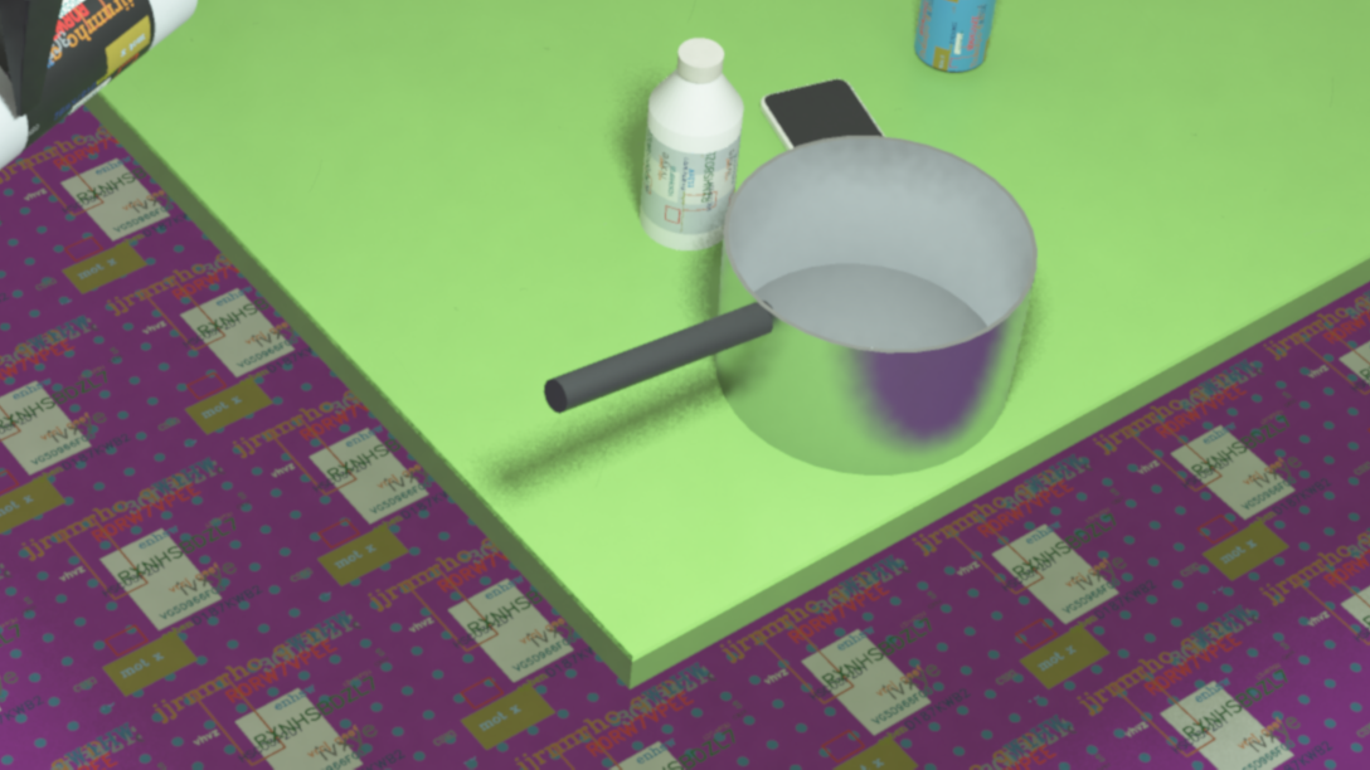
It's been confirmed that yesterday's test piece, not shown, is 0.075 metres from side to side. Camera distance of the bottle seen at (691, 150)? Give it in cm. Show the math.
Actual span ≈ 6.1 cm
Opposite edges: (647, 140), (738, 148)
Span in pixels = √((738 − 647)² + (148 − 140)²) = 91 px
Focal length ≈ 3570 px
Distance from the camera = focal length × actual span / span in pixels = 3570 × 6.1 / 91 = 239.3 cm
